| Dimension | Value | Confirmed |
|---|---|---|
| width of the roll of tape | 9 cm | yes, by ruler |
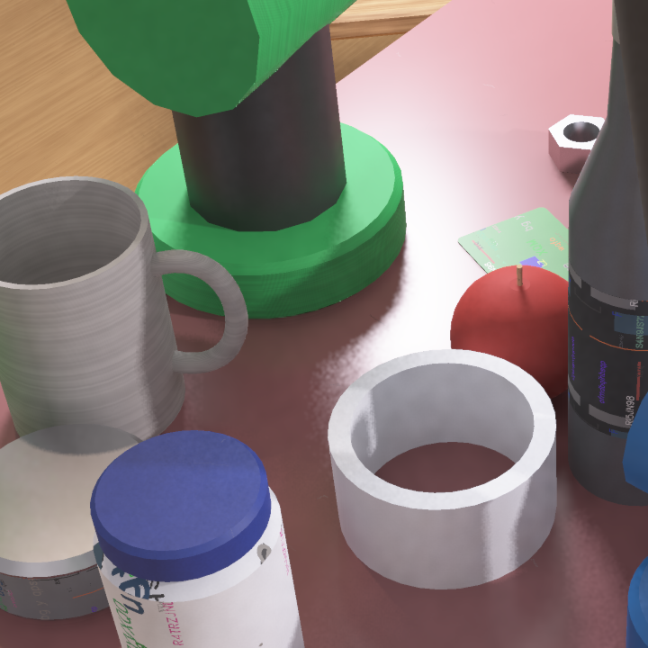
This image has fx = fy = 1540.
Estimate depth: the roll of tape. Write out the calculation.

Actual size = 9.0 cm (your figure)
Opposite edges: (332, 469), (555, 469)
Size in pixels = 555 - 332 = 223 px
Depth = focal length * actual size / size in pixels = 1540 * 9.0 / 223 = 62.2 cm
